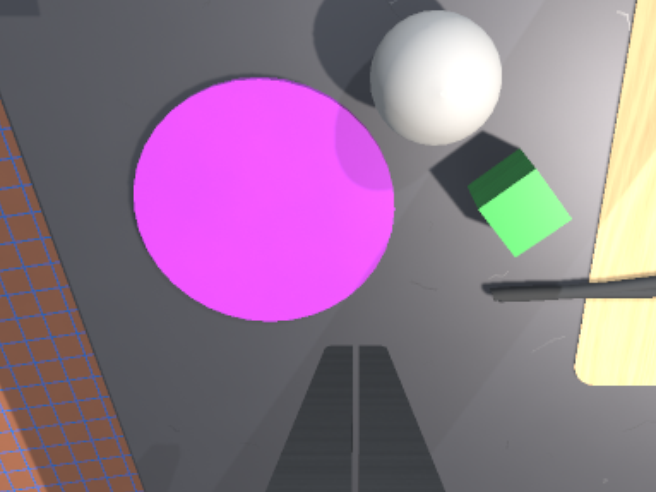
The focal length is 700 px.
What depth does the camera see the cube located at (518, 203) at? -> 242mm
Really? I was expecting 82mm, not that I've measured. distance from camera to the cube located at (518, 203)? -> 242mm
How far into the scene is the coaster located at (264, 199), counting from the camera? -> 264mm
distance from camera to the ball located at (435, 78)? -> 206mm
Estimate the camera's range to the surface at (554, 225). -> 245mm
